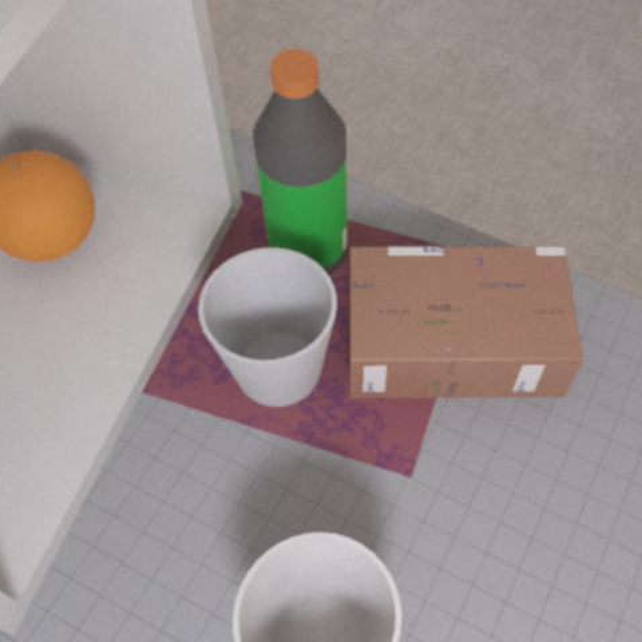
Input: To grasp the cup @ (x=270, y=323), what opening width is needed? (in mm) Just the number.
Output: 89
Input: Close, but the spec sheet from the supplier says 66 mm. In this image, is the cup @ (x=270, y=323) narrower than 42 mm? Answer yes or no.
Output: No
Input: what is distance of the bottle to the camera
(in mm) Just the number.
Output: 401
